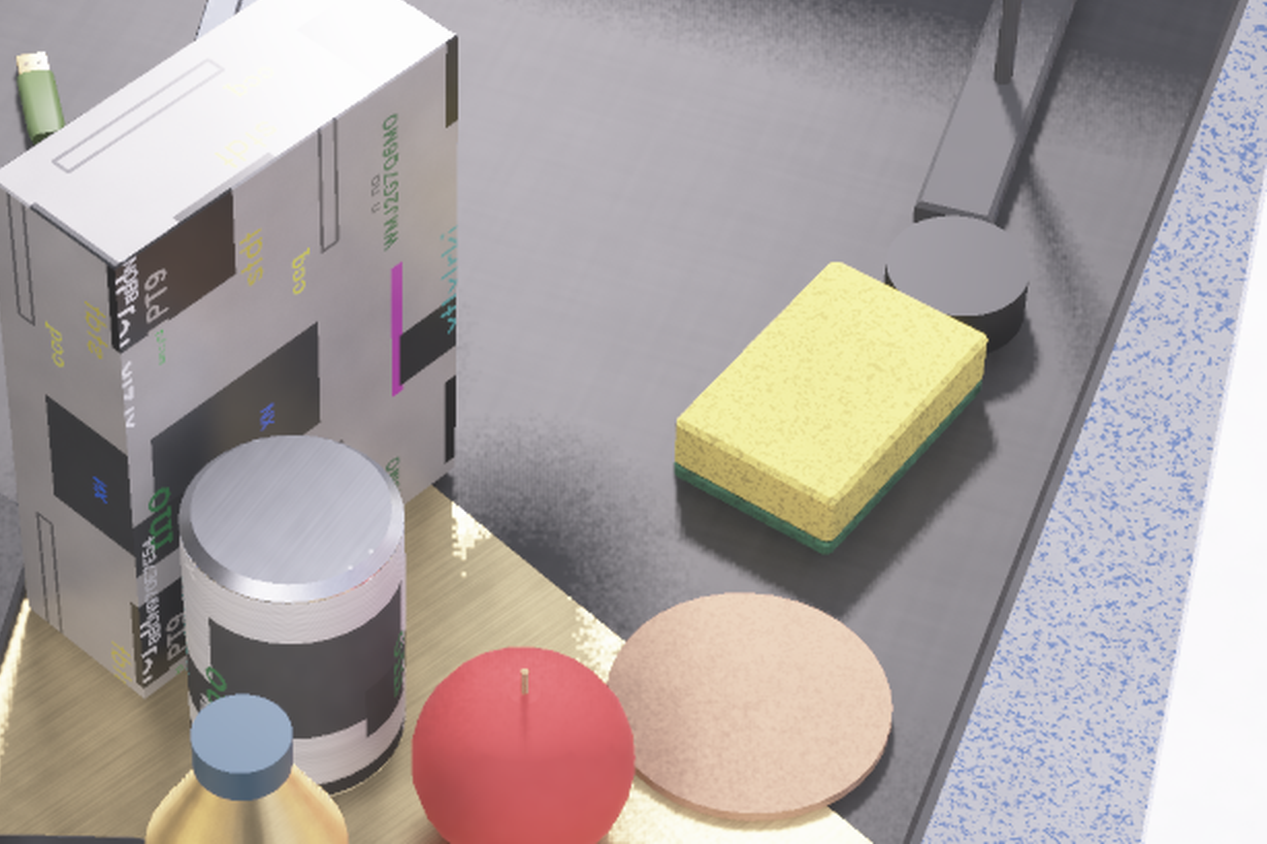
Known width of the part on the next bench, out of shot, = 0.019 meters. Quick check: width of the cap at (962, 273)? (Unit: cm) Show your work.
Depth ≈ 165.7 cm
Edge pixels: (904, 231), (1025, 310)
Apparent size = √((1025 - 904)² + (310 - 231)²) = 145 px
Focal length ≈ 4440 px
True size = depth · apparent size / focal length = 165.7 · 145 / 4440 = 5.4 cm
